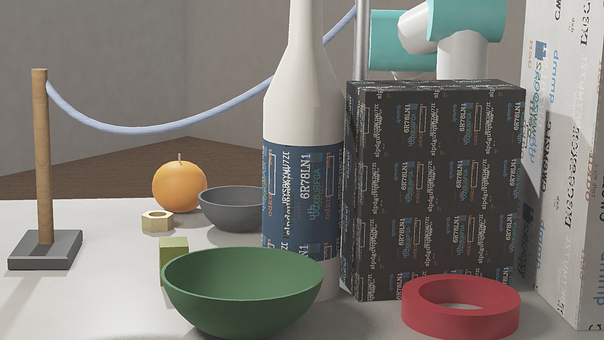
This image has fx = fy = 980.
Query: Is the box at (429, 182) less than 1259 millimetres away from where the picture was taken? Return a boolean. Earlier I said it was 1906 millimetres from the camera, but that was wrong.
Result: True
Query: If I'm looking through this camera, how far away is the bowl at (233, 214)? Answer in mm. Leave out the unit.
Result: 1094
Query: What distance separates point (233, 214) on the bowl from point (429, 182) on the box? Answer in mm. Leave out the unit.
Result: 275
